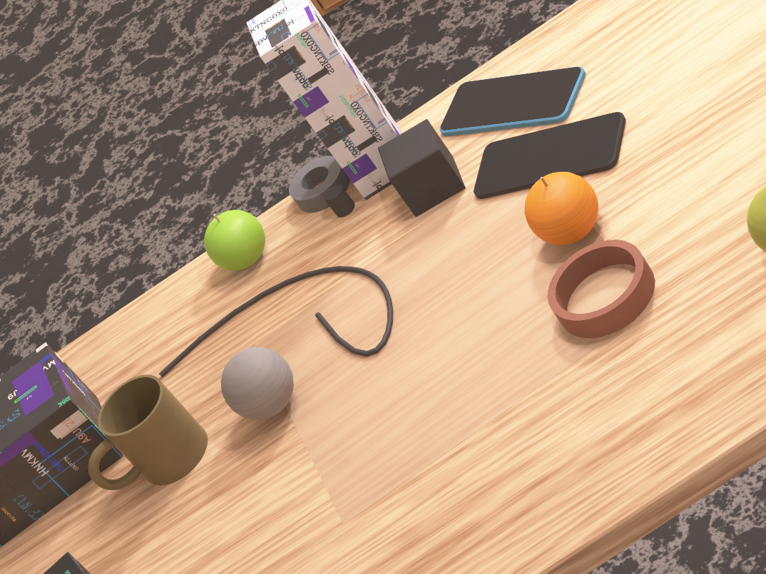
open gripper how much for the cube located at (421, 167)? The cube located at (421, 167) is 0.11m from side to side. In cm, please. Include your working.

Physical size ~ 11.0 cm (given)
So the width is 11.0 cm.
